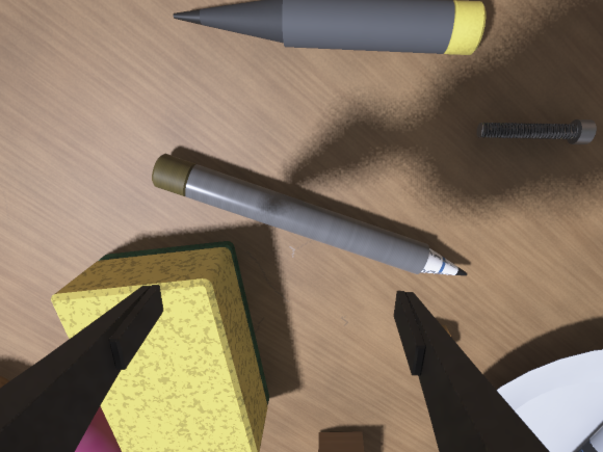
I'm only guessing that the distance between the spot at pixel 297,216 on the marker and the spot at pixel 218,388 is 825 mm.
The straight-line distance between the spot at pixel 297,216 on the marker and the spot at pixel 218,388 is 79 mm.
